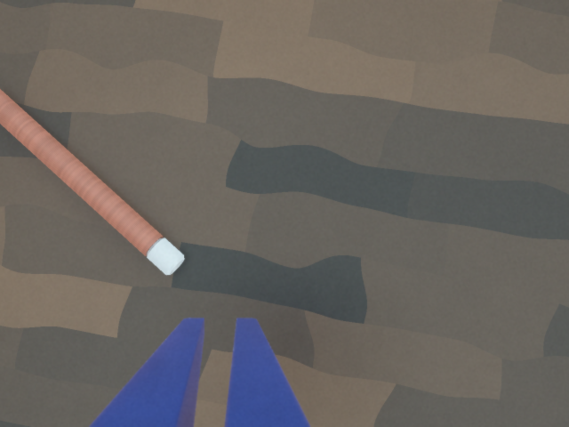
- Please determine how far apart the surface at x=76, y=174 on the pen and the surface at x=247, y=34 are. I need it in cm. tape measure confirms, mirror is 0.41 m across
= 9
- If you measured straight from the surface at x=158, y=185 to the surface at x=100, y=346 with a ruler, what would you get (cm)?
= 6.9
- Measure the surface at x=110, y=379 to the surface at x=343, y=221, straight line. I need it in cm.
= 11.2
